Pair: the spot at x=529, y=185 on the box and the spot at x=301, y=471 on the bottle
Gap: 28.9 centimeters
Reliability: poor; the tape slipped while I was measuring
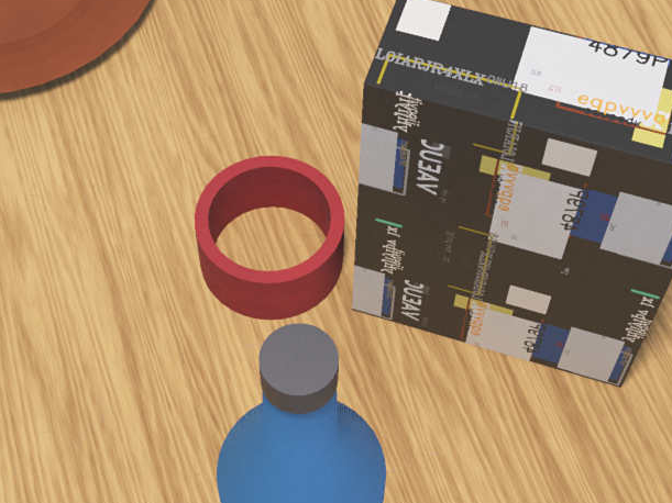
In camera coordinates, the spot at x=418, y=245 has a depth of 76.3 centimeters.
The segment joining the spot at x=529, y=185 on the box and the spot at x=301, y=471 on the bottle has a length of 20.9 centimeters.
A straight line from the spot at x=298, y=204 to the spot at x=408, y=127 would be 22.2 centimeters long.
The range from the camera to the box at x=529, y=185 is 68 centimeters.
